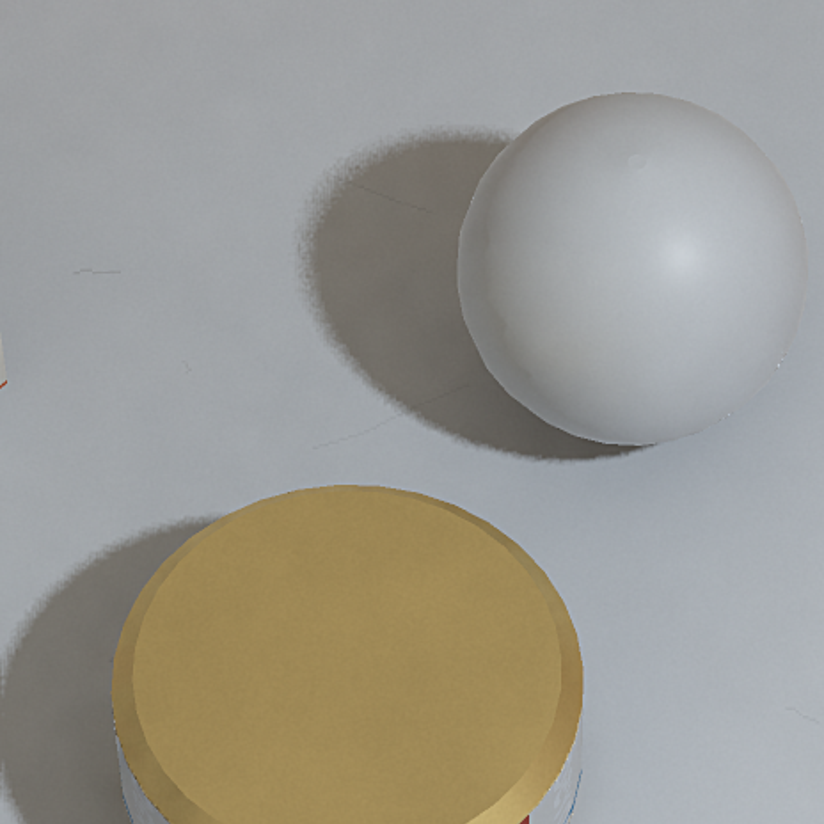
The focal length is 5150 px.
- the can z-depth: 918 millimetres
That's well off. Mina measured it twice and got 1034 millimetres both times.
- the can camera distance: 1034 millimetres
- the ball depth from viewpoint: 1062 millimetres
